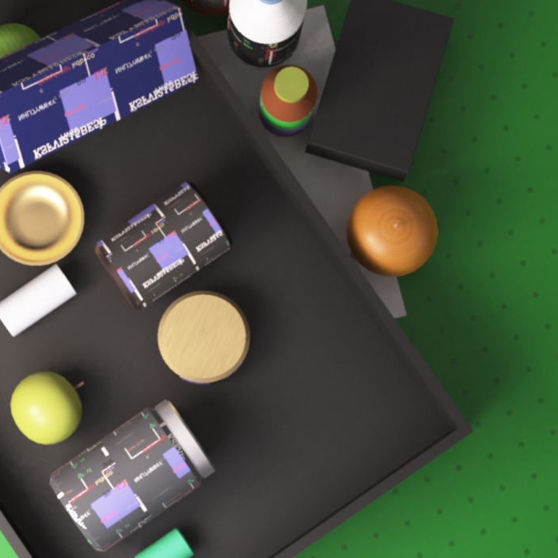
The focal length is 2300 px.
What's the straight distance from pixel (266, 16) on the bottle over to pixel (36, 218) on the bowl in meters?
around 0.31 metres
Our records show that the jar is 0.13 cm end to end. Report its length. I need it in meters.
Roughly 0.13 metres. The 0.13 cm figure must have the wrong number or unit.
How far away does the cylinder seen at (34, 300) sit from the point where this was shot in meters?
around 2.12 metres
